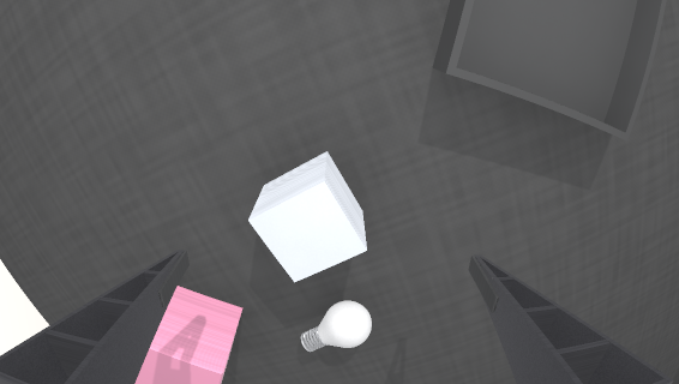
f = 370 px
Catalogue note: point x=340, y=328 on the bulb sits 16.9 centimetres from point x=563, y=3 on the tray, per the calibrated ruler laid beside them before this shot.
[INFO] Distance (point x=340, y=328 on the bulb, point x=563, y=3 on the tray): 16.9 centimetres
